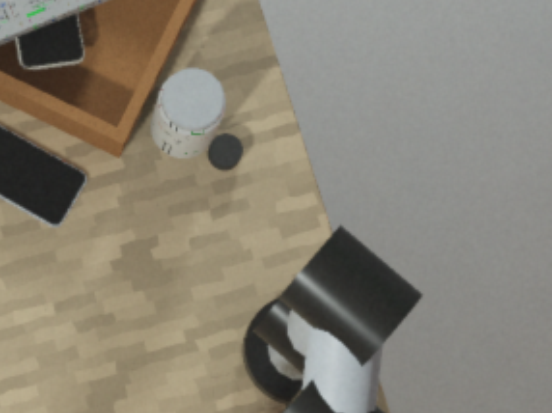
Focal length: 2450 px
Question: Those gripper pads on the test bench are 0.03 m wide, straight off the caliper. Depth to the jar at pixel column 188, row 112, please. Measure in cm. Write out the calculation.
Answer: Real span ≈ 6.8 cm
Endpoints: (158, 100), (216, 125)
Span in pixels = sqrt((216 - 158)^2 + (125 - 100)^2) = 63 px
Depth = focal length * real span / span in pixels = 2450 * 6.8 / 63 = 264.4 cm
